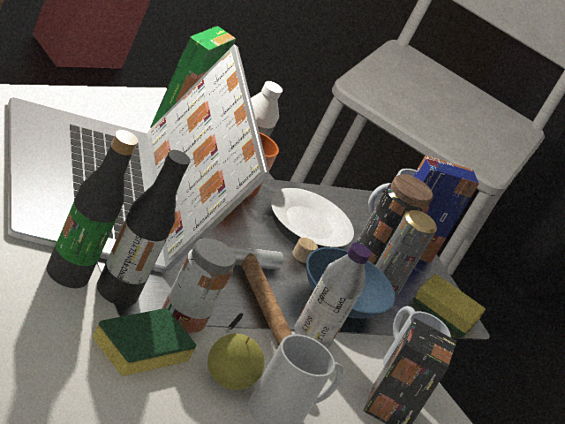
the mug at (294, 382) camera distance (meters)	1.78
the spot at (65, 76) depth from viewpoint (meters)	3.57
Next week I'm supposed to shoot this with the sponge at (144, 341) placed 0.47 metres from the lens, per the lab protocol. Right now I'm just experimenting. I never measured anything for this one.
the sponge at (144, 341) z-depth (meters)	1.81
